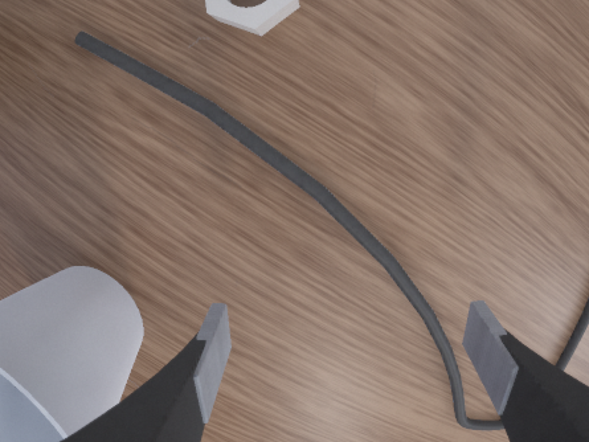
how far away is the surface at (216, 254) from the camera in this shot 17 centimeters
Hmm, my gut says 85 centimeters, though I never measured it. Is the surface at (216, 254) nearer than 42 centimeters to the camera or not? yes
